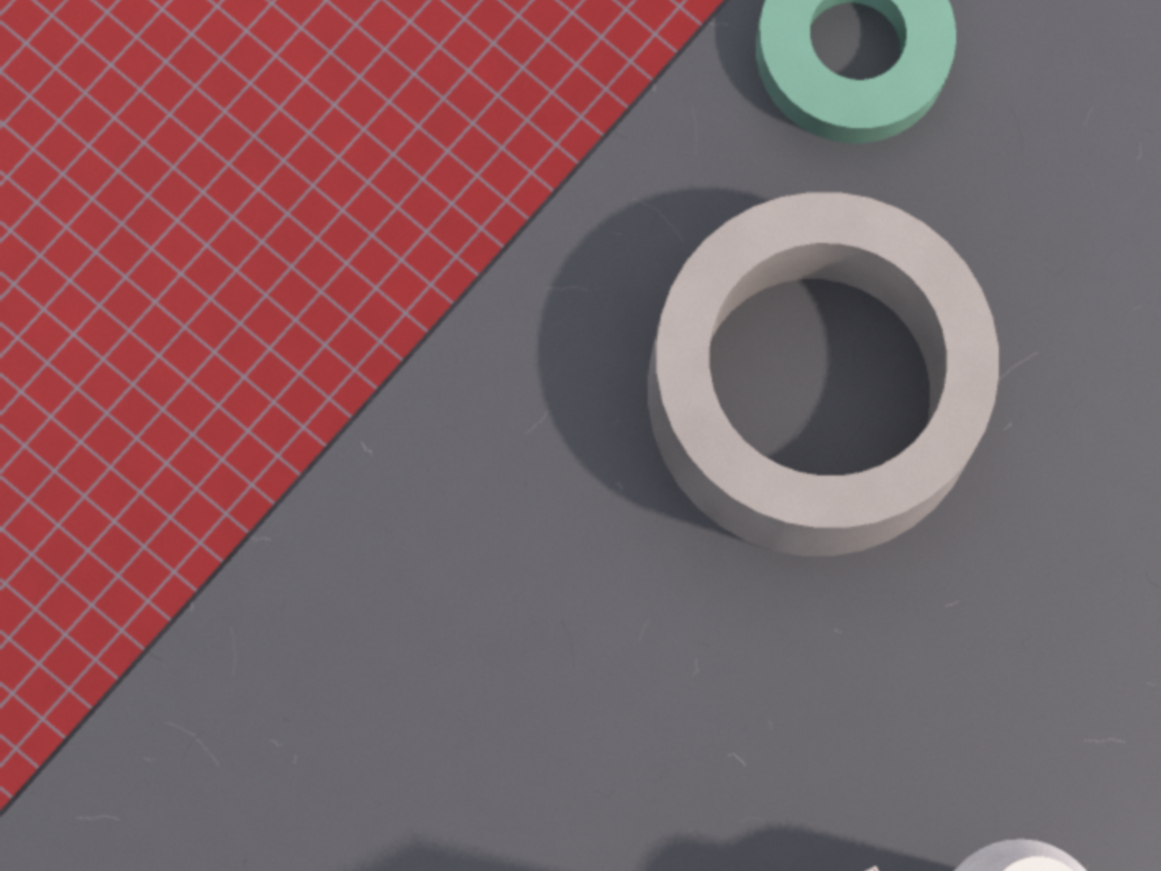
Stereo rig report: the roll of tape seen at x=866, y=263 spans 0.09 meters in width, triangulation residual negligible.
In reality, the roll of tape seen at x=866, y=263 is 0.09 meters wide.
